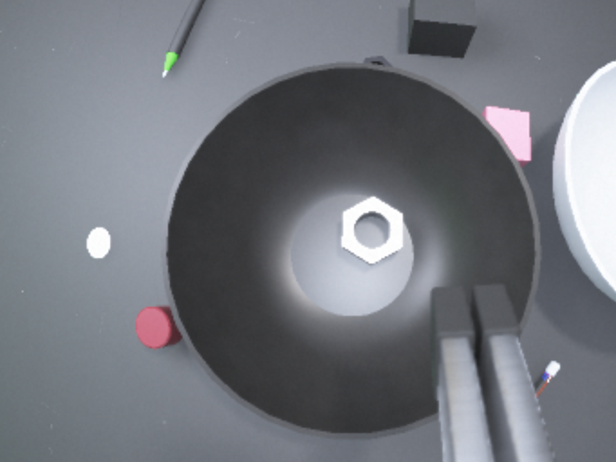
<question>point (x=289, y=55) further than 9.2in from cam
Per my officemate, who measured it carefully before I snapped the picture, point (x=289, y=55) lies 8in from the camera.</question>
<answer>no</answer>
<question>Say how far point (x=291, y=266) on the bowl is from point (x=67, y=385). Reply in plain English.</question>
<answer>It comes to 5.6in.</answer>
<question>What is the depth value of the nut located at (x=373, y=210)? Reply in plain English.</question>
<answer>Depth: 6.7in.</answer>
